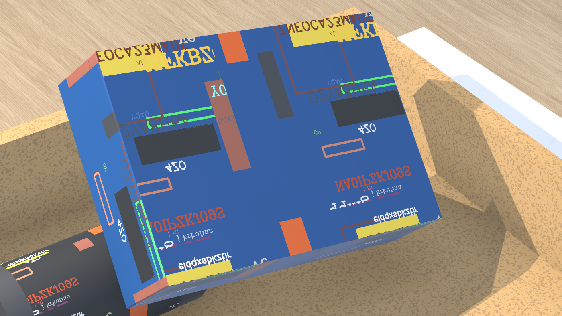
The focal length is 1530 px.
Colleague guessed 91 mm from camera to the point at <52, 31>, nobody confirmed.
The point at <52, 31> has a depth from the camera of 2975 mm.
